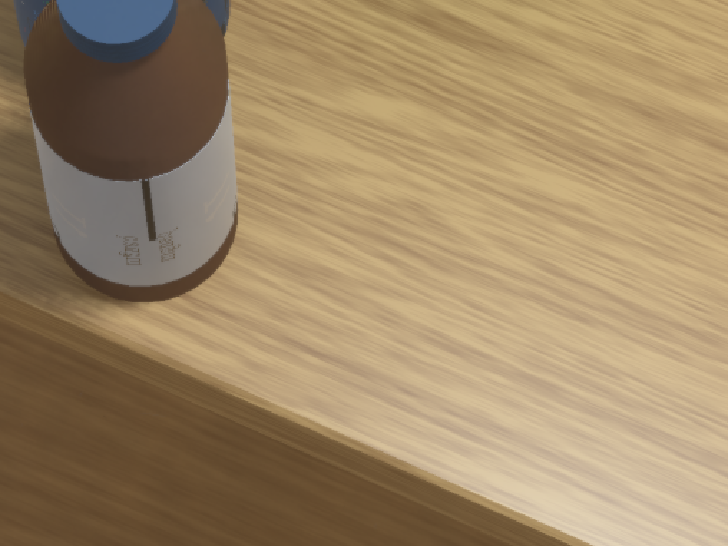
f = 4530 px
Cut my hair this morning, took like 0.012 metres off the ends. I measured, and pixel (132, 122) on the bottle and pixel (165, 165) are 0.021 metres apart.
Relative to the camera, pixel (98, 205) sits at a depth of 1.025 metres.
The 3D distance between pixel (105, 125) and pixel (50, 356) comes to 0.837 metres.
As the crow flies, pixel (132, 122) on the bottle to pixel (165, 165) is 0.021 metres.
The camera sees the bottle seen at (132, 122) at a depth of 0.984 metres.
